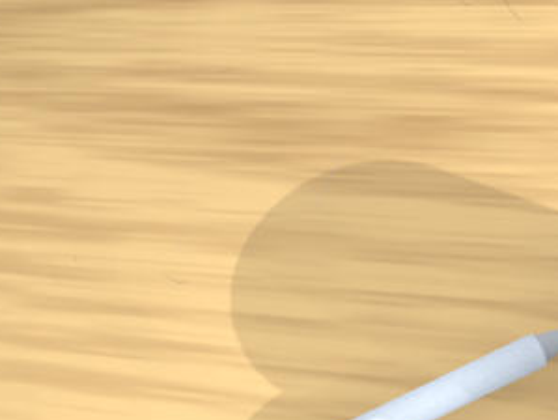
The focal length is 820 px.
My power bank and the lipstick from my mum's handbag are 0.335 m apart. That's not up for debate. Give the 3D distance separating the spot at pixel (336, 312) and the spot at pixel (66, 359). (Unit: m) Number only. 0.08
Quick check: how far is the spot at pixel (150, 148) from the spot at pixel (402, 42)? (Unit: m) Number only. 0.09
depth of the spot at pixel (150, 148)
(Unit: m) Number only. 0.282
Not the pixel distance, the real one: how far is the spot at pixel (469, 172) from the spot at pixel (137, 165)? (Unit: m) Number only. 0.108
